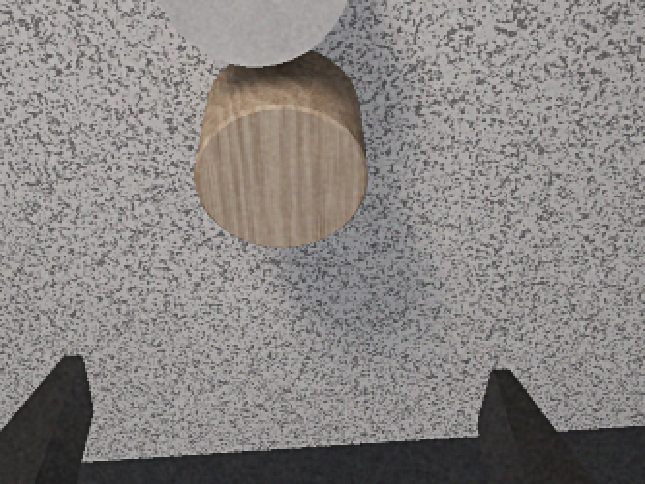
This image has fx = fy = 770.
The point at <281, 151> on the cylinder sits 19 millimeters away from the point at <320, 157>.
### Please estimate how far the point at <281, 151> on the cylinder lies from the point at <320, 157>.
19 millimeters

